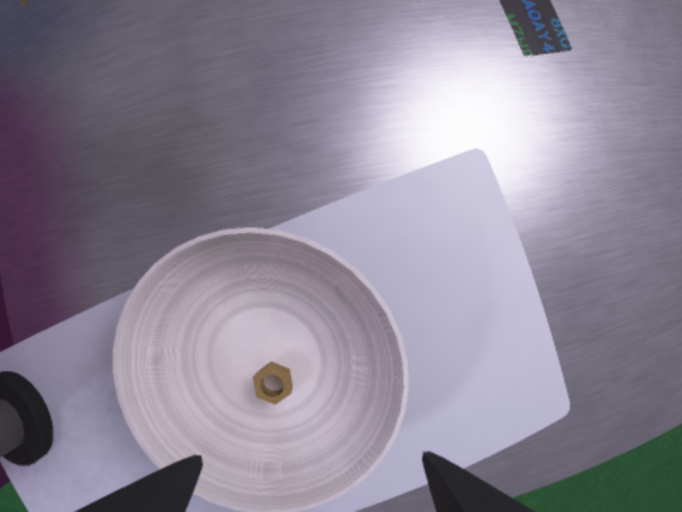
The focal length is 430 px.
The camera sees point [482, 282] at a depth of 30.9 centimeters.
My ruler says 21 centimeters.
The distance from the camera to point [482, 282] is 21 centimeters.
